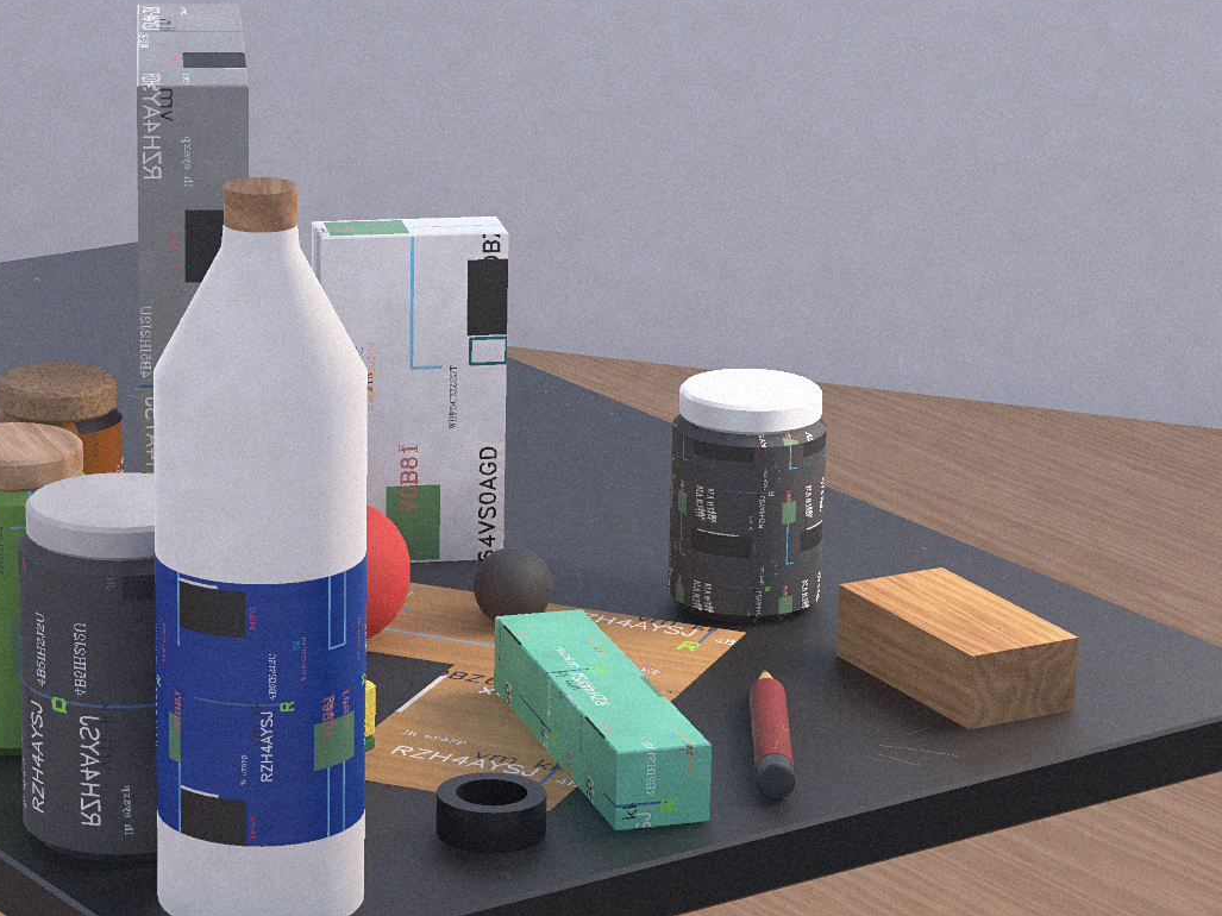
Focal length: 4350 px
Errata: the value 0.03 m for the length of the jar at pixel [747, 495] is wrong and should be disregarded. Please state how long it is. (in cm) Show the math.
Distance ≈ 220.4 cm
Edge pixels: (743, 622), (751, 369)
Span in the image = √((751 - 743)² + (622 - 369)²) = 253 px
True span = distance × span in the image / focal length = 220.4 × 253 / 4350 = 12.8 cm
